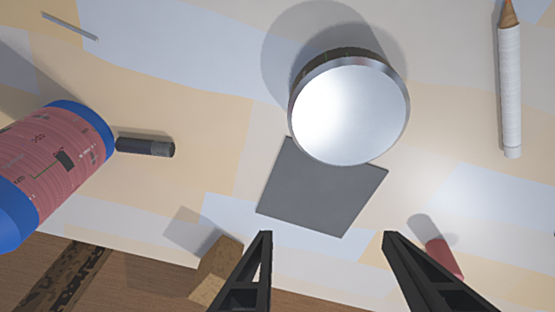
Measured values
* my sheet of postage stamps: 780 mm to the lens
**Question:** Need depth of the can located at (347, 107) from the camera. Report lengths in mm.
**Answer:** 195 mm

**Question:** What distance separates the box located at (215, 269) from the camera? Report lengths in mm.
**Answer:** 295 mm

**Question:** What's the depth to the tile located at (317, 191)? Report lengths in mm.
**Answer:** 281 mm

